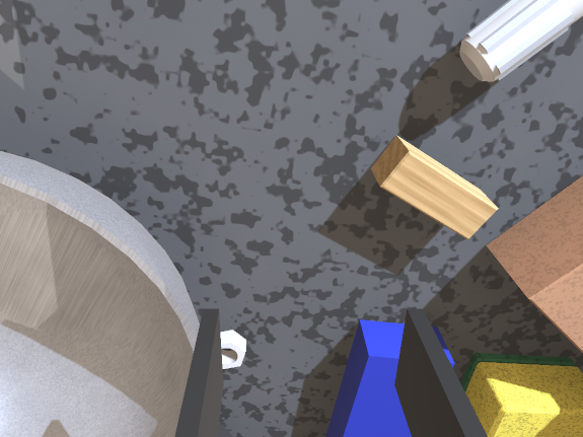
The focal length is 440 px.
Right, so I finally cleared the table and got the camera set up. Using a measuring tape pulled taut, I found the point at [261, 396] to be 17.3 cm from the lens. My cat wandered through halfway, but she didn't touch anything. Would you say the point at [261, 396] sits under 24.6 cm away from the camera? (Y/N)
Y.

